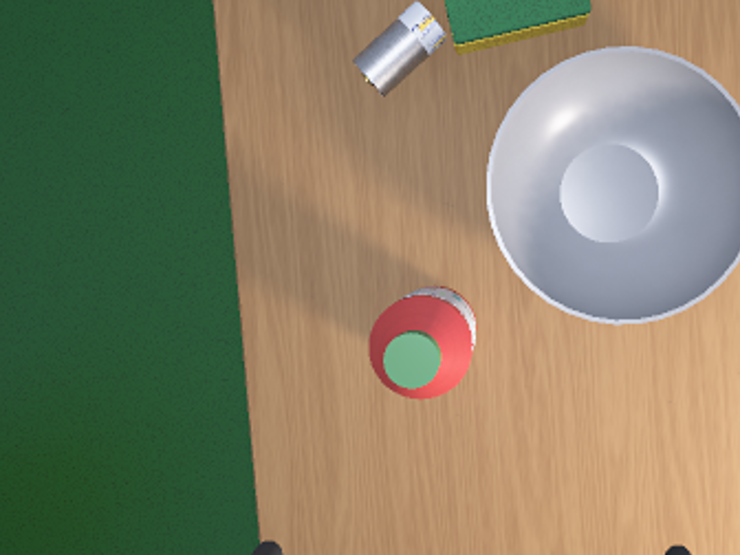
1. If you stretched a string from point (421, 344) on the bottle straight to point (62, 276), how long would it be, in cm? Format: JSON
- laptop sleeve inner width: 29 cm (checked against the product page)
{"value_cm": 135.6}
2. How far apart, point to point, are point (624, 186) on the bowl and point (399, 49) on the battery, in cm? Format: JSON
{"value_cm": 18.7}
